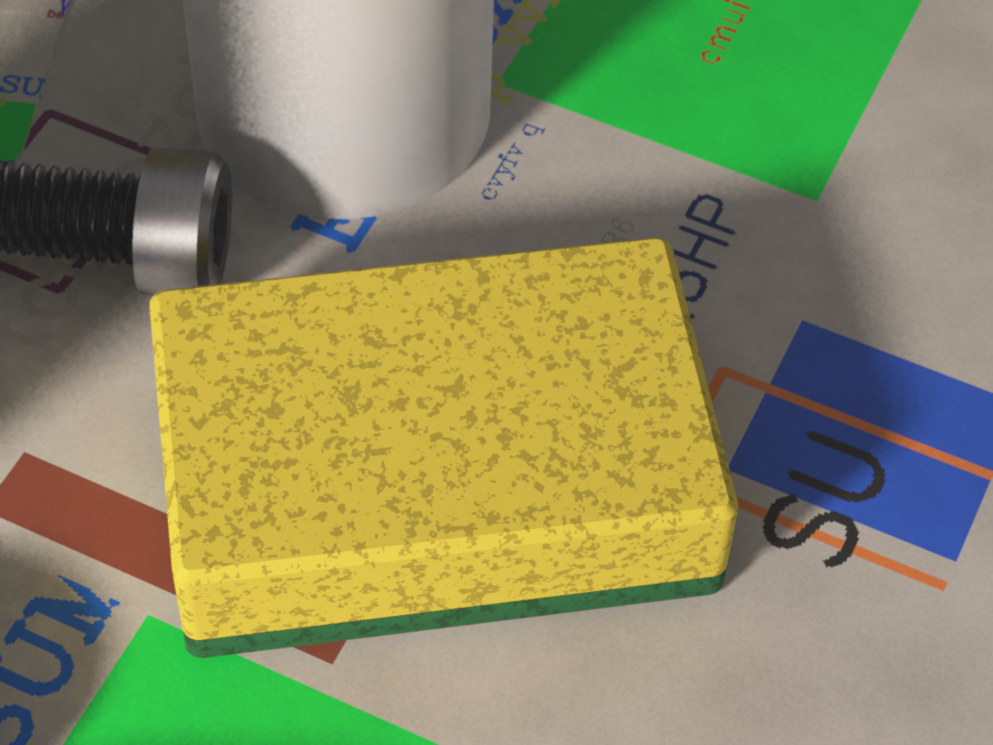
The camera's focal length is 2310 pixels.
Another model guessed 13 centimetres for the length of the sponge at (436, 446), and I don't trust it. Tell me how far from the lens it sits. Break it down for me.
Physical size ≈ 10.4 cm
Edges: (163, 476), (712, 408)
Size in pixels = √((712 − 163)² + (476 − 408)²) = 553 px
Distance = focal length × physical size / size in pixels = 2310 × 10.4 / 553 = 43.4 cm
